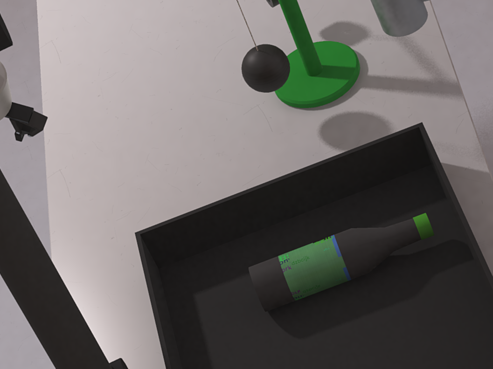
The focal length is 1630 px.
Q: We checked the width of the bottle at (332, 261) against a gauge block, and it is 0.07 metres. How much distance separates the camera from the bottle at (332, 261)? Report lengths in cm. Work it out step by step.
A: True size ~ 7.0 cm (your figure)
Edge pixels: (334, 235), (351, 279)
Apparent size = sqrt((351 - 334)**2 + (279 - 235)**2) = 47 px
Depth = focal length * true size / apparent size = 1630 * 7.0 / 47 = 242.8 cm
